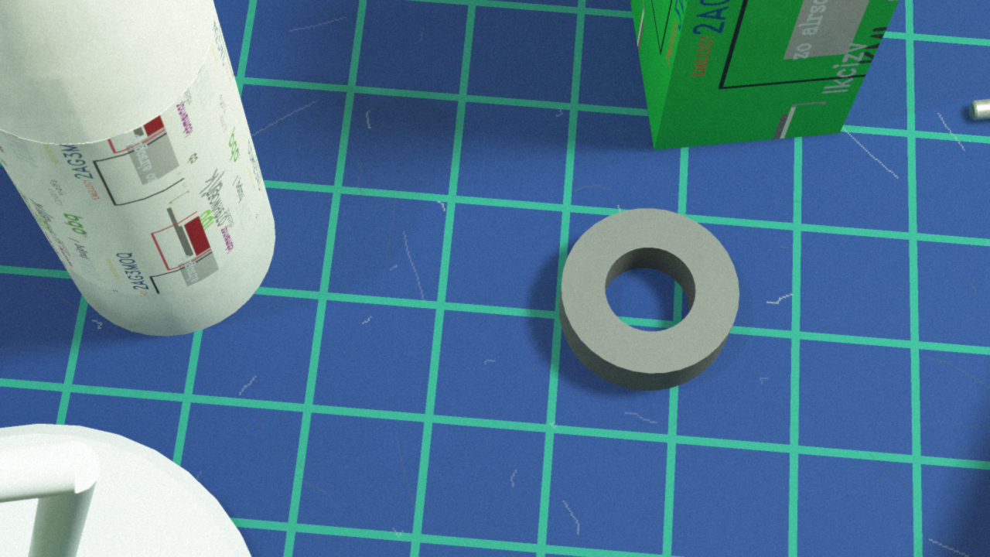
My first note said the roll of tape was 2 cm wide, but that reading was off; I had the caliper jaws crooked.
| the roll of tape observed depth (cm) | 57 |
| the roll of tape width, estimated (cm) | 6 |
